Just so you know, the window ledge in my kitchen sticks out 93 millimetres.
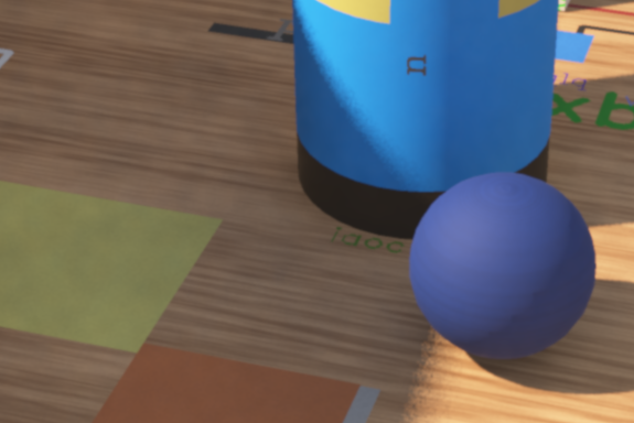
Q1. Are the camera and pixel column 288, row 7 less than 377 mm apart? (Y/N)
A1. N

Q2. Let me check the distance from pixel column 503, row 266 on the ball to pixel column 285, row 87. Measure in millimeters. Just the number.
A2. 148

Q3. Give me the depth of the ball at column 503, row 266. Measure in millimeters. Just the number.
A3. 388

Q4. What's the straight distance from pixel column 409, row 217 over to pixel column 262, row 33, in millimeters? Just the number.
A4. 116

